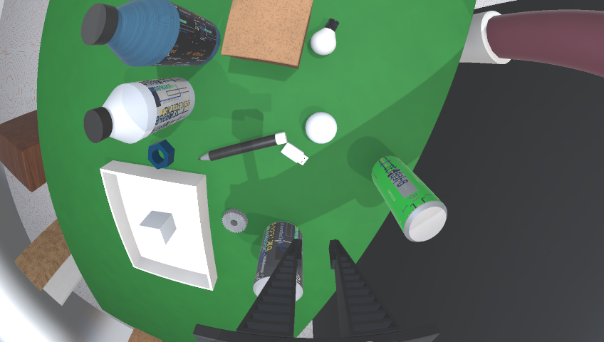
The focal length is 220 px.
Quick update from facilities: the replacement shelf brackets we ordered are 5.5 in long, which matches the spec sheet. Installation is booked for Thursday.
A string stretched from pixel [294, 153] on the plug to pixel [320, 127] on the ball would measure 2.5 in.
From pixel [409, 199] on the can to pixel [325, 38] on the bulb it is 7.8 in.
